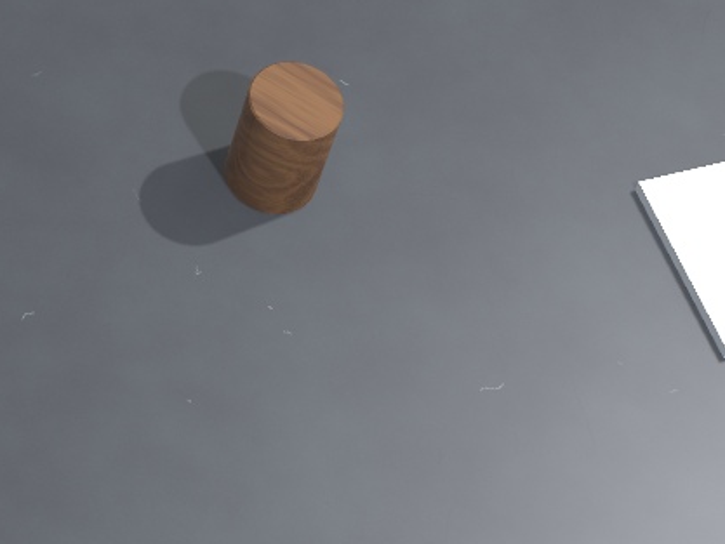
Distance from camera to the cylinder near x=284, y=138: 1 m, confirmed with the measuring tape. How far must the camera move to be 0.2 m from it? Going by the figure you gave, it's 0.8 m.
